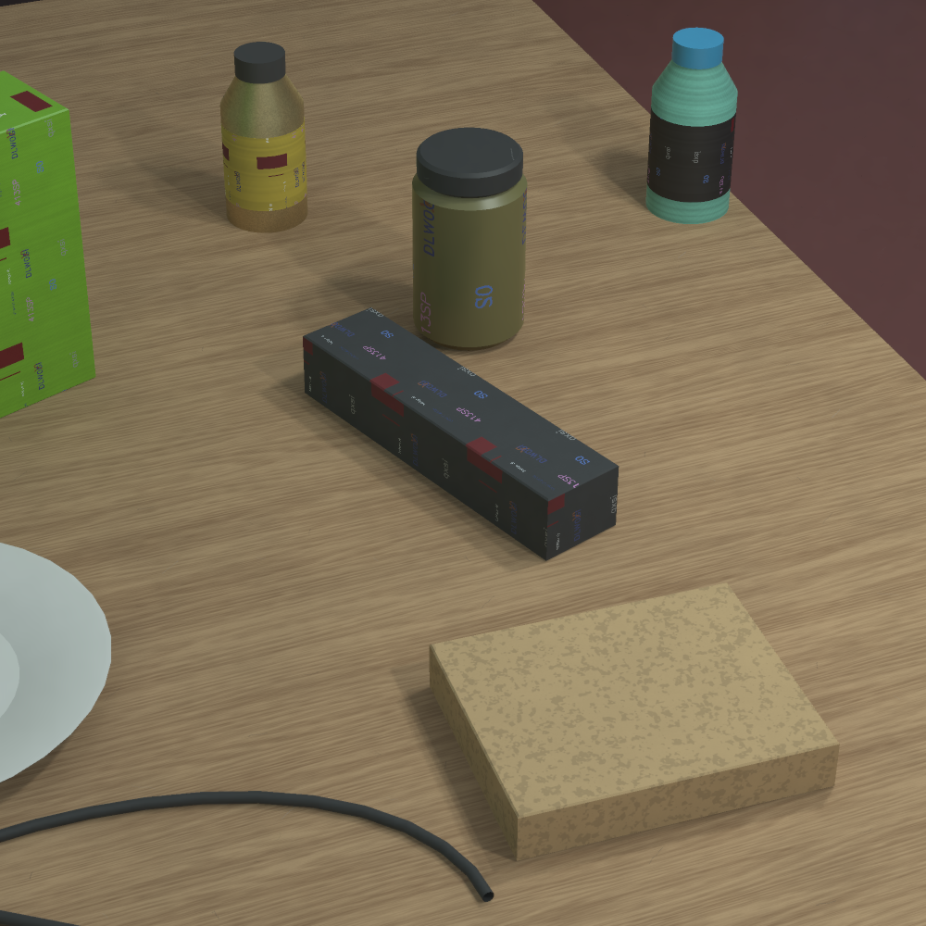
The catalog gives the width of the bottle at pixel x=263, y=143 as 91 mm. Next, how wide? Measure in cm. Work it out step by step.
Actual size = 9.1 cm (from the question)
So the width is 9.1 cm.
